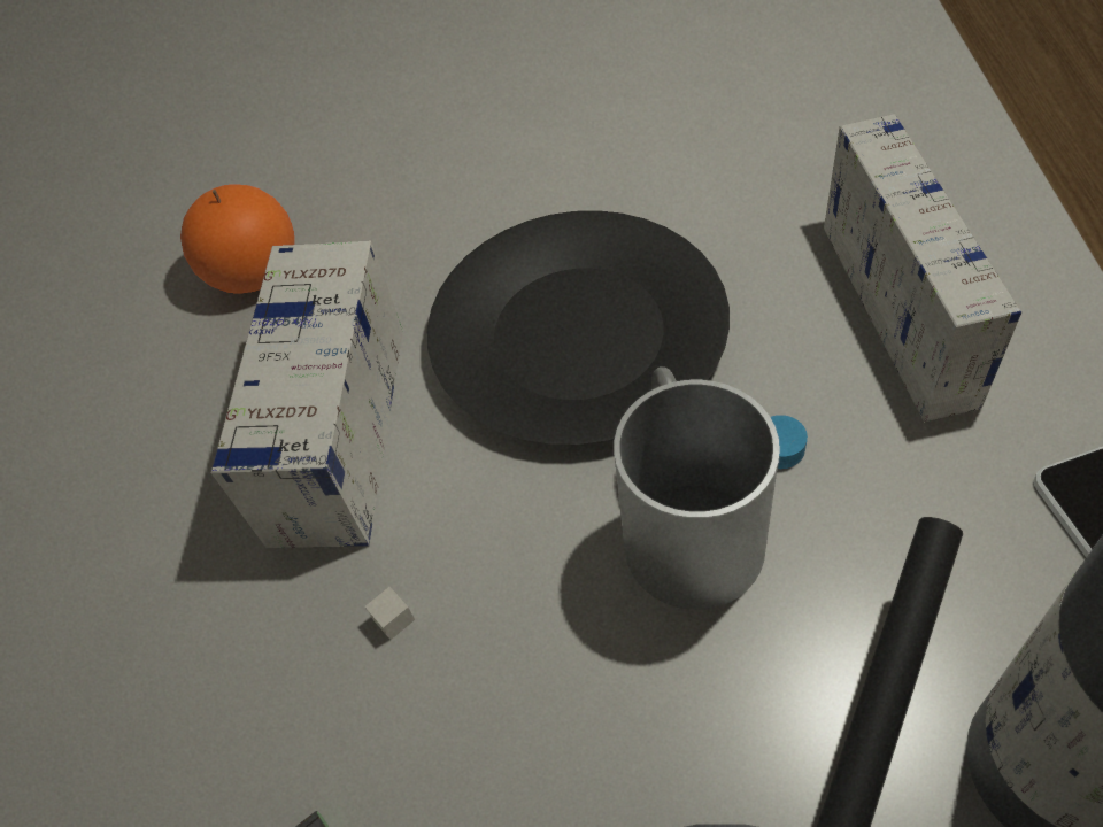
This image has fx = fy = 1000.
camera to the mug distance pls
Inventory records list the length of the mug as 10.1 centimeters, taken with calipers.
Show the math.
Physical size ≈ 10.1 cm (your figure)
Edge pixels: (674, 606), (706, 380)
Size in the image = √((706 - 674)² + (606 - 380)²) = 228 px
Distance = focal length × physical size / size in the image = 1000 × 10.1 / 228 = 44.3 cm
